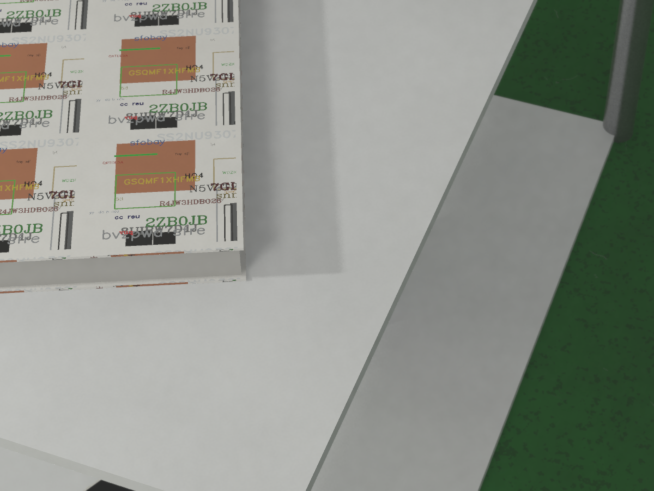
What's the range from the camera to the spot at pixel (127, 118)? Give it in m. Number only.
0.591
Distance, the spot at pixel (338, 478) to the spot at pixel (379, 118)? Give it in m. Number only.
0.31
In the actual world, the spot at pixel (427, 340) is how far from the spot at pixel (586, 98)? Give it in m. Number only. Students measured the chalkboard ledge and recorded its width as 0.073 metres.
0.225
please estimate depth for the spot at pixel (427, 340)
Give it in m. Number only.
0.933
